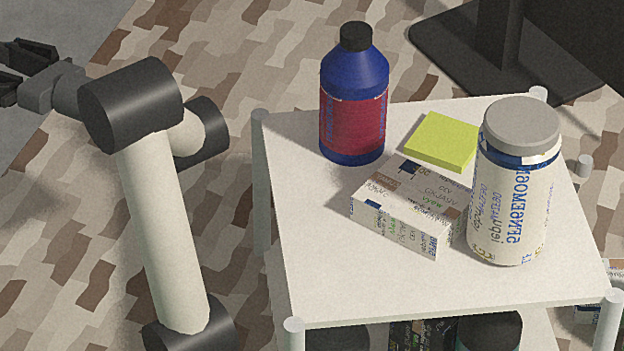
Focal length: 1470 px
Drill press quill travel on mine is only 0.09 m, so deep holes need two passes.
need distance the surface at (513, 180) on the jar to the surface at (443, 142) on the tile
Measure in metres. 0.19 m.
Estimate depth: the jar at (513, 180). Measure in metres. 1.24 m.
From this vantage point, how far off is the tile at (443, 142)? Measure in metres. 1.42 m.
